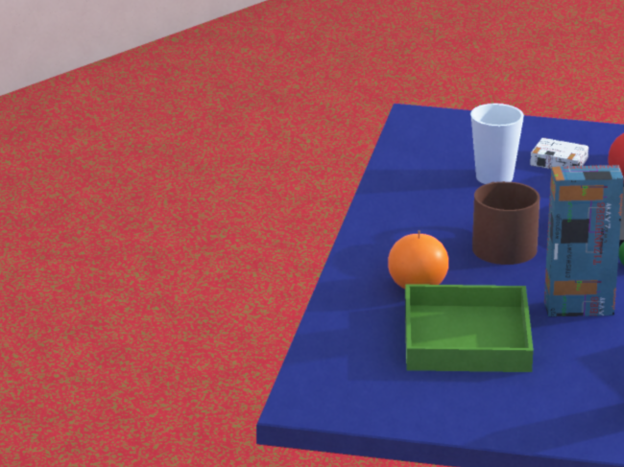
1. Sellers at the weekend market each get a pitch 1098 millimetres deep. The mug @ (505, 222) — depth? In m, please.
3.19 metres
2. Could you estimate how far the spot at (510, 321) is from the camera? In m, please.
3.08 metres
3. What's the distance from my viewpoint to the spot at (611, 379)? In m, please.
2.96 metres
